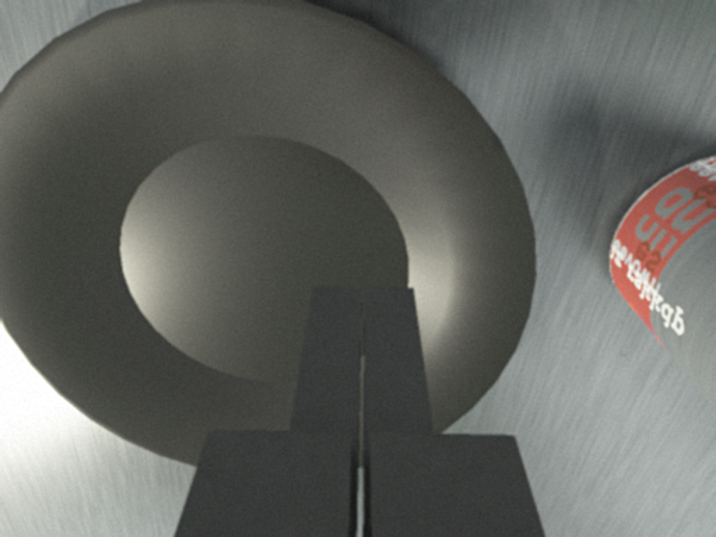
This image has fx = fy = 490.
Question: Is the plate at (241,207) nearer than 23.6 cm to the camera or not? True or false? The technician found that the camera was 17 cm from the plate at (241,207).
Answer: true

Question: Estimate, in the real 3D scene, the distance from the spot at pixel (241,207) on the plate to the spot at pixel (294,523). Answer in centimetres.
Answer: about 12.6 cm

